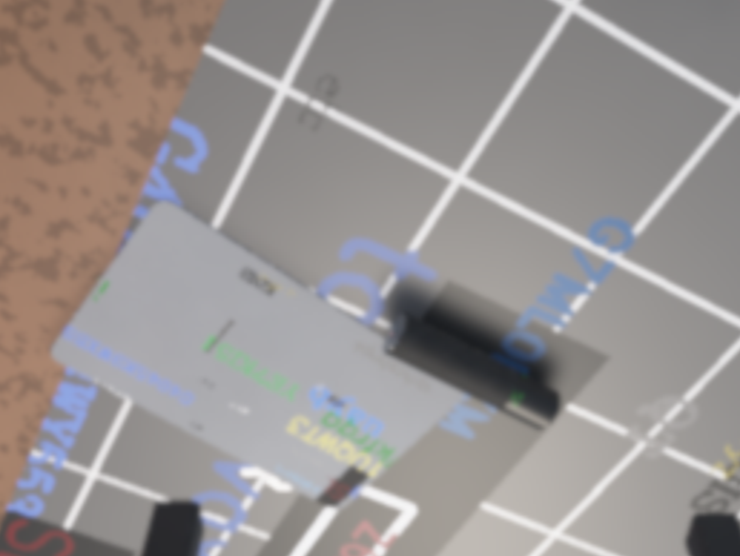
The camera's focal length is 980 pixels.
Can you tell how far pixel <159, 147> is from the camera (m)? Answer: 0.204 metres
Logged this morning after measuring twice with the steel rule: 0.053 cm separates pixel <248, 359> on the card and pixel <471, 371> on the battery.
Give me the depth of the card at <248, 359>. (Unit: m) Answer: 0.232 metres
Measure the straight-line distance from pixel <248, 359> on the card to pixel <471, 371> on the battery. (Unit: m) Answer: That 0.053 cm doesn't fit this picture. I'd estimate 0.053 metres.
